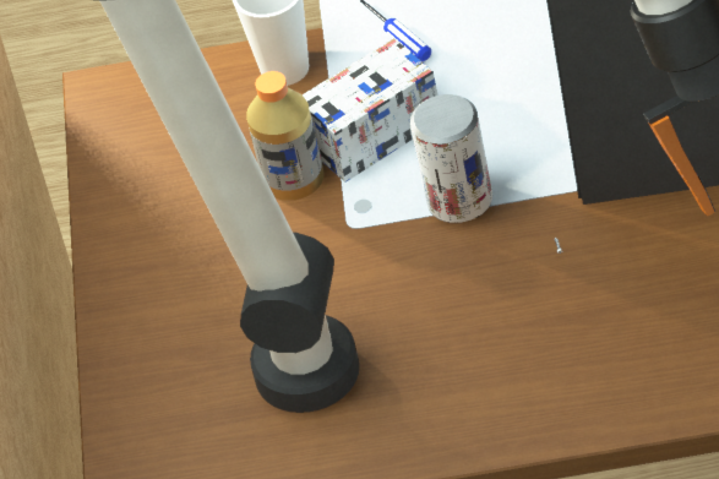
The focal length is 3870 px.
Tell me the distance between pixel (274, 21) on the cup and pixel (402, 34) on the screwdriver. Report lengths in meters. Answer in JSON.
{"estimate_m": 0.15}
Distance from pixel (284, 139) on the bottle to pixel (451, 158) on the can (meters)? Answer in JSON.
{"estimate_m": 0.18}
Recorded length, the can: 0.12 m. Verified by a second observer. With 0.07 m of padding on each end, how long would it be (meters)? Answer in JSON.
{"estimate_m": 0.26}
